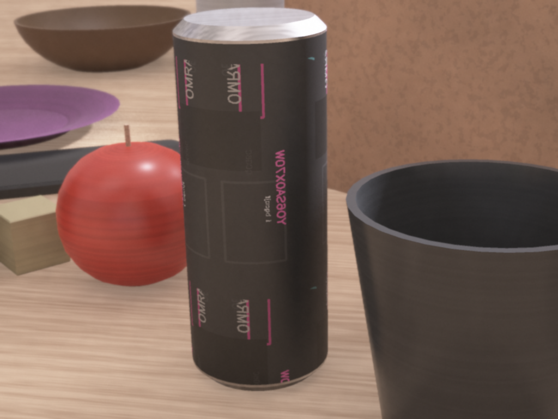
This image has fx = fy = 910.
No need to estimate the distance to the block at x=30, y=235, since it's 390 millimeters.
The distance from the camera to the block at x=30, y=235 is 390 millimeters.
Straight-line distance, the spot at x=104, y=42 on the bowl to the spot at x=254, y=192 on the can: 525 millimeters.
